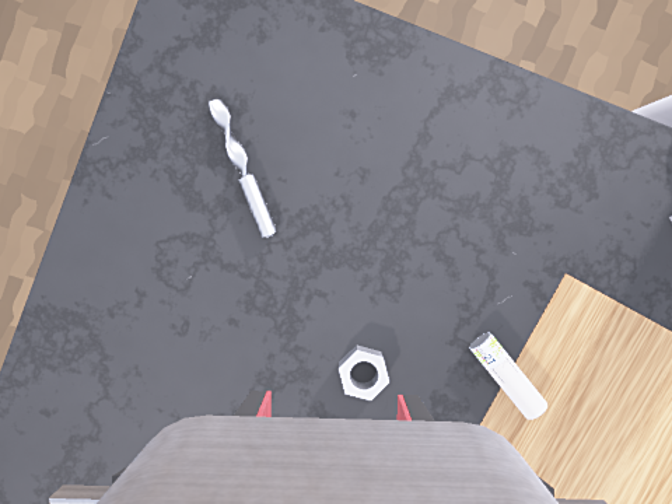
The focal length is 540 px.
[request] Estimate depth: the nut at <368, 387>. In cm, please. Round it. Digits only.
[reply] 38
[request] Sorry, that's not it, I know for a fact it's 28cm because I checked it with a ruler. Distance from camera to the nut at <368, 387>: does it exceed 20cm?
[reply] yes
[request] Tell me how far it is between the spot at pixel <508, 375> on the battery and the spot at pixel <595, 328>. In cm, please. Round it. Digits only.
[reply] 6
